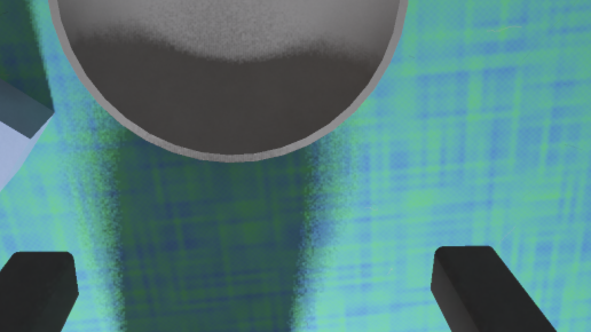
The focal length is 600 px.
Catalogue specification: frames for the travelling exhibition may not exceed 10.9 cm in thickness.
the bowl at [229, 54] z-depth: 22.7 cm
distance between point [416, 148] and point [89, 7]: 13.9 cm
